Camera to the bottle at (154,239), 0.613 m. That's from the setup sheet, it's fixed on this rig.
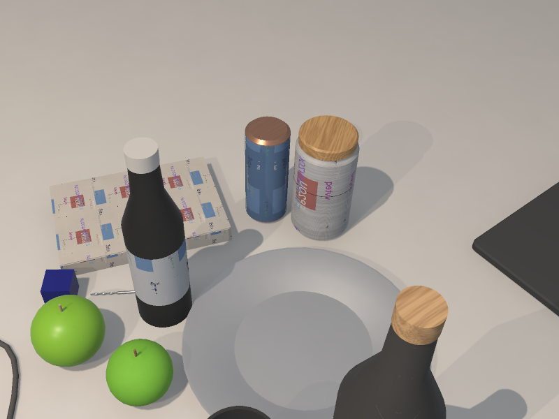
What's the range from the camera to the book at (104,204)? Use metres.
The camera is 0.81 m from the book at (104,204).
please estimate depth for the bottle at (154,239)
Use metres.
That's given as 0.613 m.
